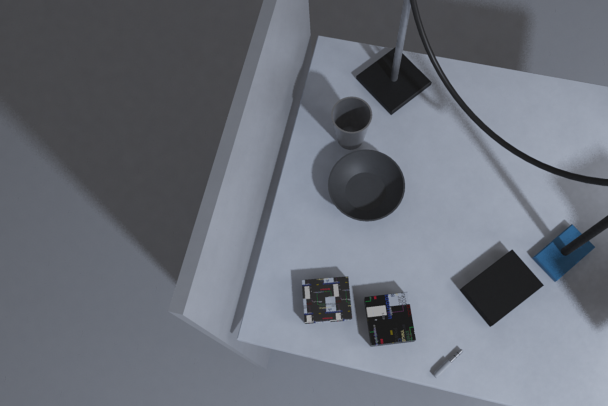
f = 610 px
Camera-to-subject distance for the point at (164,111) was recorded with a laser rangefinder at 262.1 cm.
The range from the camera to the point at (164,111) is 262.1 cm.
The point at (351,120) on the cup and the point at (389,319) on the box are 50.1 cm apart.
